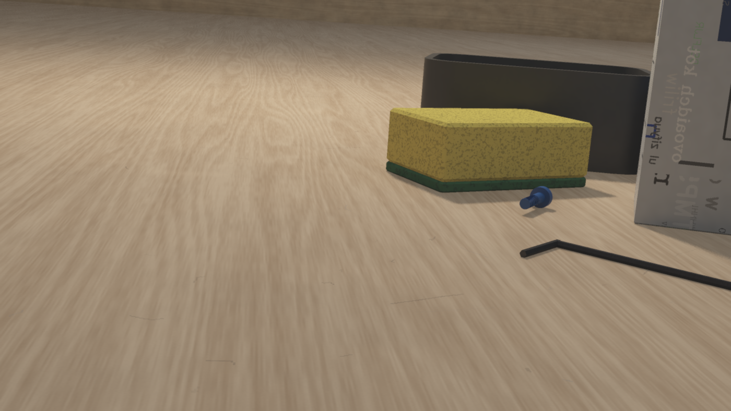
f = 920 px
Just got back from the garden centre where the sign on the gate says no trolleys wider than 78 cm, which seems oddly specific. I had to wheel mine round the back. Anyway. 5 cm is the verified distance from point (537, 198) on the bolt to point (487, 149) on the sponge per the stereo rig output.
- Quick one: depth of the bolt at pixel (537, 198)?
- 45 cm
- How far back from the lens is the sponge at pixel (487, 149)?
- 49 cm
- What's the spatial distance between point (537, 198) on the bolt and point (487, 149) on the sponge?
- 5 cm
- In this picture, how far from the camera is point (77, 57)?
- 118 cm
